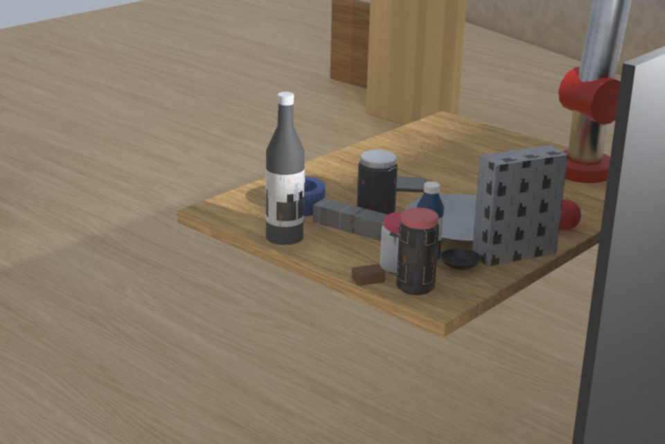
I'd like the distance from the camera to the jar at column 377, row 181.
Roughly 2.33m

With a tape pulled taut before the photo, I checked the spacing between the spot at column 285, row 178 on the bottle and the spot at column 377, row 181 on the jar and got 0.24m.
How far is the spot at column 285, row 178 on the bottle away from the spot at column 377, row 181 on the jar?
0.24m

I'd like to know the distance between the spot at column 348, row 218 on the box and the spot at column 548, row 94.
Roughly 3.69m

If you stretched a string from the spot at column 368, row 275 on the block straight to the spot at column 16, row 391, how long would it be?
Roughly 1.45m

